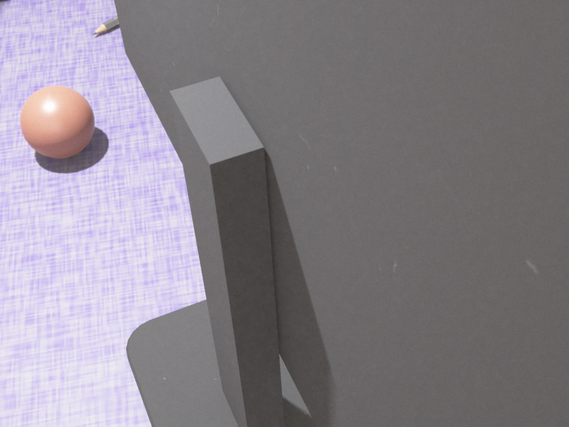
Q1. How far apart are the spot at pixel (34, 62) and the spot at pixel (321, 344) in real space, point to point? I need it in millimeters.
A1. 612 mm.

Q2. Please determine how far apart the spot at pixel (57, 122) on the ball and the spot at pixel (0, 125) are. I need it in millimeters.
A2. 115 mm.

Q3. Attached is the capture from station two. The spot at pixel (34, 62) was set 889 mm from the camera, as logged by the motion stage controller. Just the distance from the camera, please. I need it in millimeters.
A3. 889 mm.

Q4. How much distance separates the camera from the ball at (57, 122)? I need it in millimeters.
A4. 733 mm.

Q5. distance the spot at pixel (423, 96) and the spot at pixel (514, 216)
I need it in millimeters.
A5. 41 mm.

